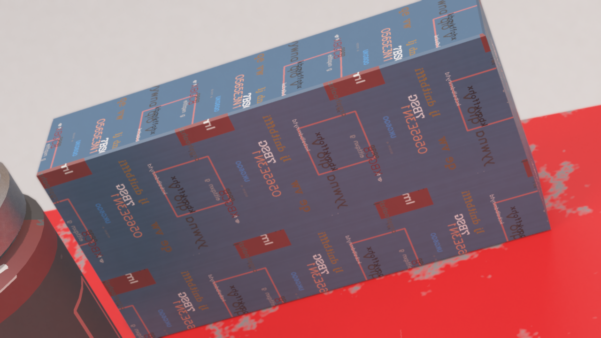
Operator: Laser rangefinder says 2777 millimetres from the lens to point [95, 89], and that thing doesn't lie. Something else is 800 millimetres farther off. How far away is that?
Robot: 3577 millimetres
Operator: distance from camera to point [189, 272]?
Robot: 672 millimetres
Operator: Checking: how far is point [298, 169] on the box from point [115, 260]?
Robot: 111 millimetres
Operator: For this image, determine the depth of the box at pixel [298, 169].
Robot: 632 millimetres
